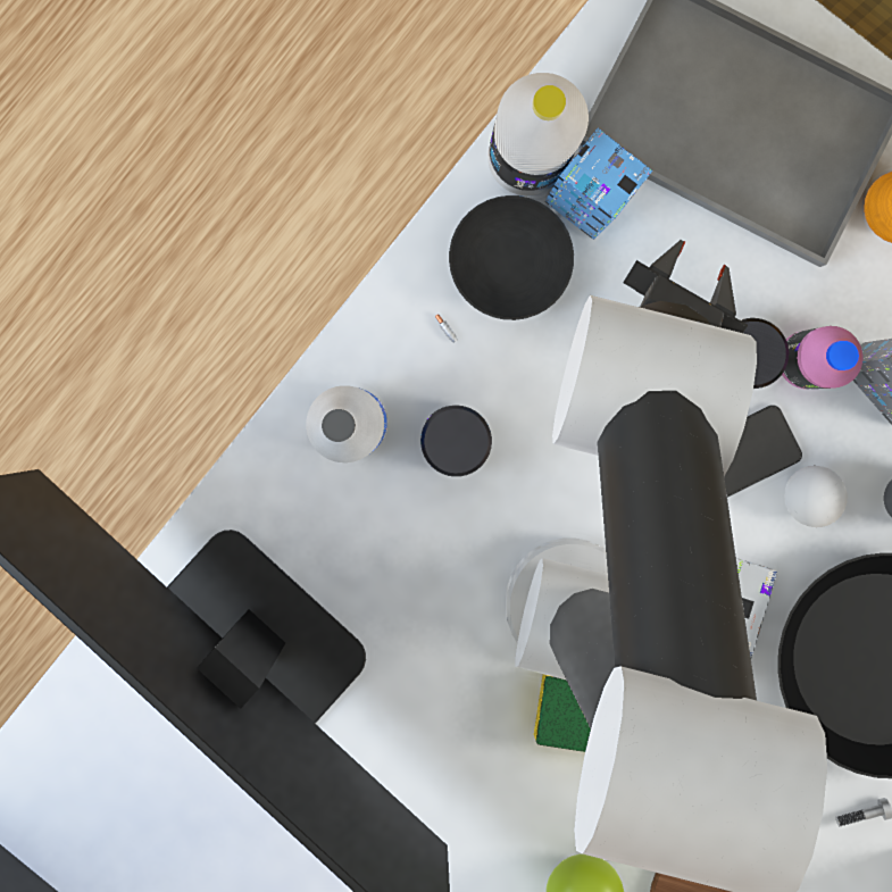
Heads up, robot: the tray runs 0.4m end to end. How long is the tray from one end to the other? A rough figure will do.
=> Using the given value, 0.4m.
